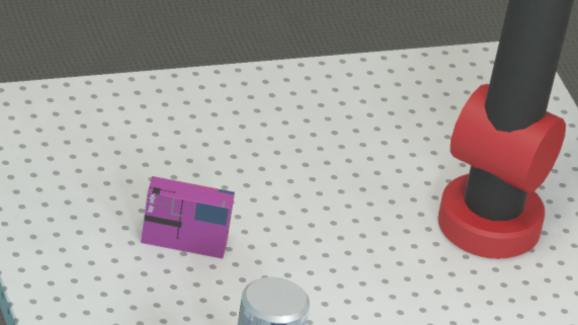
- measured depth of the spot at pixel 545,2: 3.4m
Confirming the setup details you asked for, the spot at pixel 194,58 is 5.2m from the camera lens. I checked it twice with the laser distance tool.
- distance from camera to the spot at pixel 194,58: 5.2m
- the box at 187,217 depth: 3.4m
